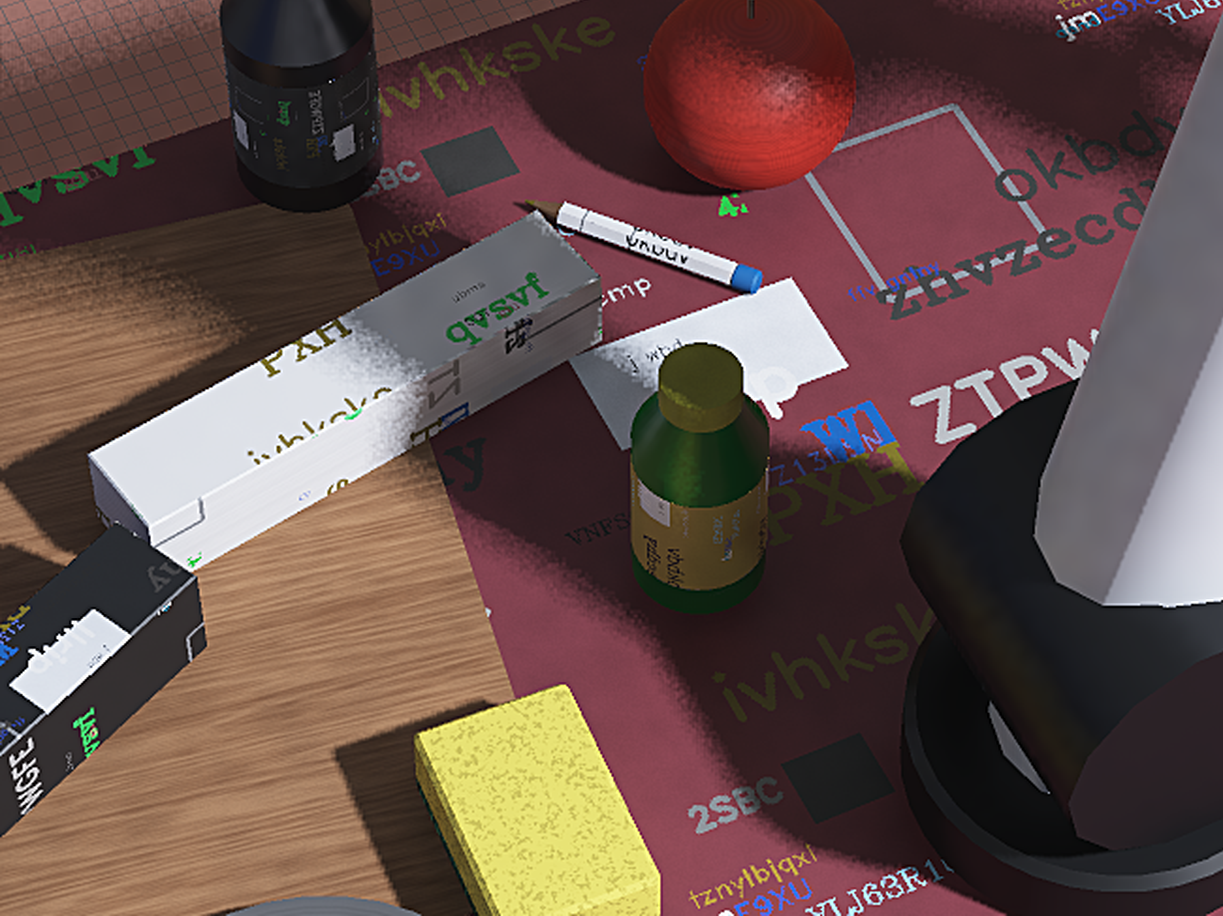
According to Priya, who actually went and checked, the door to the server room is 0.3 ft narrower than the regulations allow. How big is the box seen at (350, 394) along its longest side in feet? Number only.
0.7
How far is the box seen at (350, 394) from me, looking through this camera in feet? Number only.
4.9
